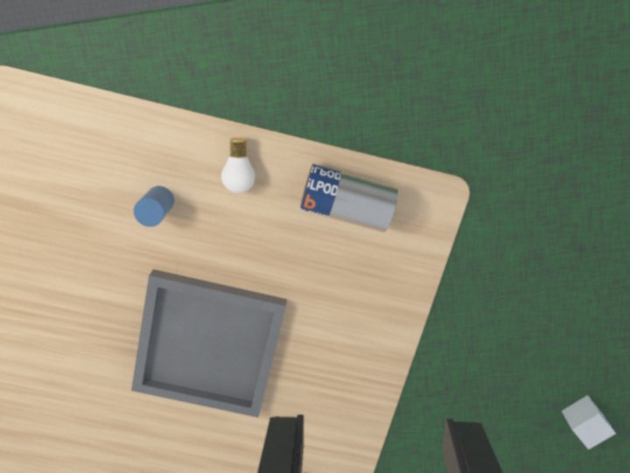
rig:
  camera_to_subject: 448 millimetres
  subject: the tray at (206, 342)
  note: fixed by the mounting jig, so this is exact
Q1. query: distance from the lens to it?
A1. 448 millimetres, going by the figure you gave.

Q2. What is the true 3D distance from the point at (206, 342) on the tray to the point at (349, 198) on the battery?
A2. 160 millimetres

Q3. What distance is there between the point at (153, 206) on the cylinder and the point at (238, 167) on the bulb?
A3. Straight line: 59 millimetres.

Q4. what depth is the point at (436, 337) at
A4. 447 millimetres.

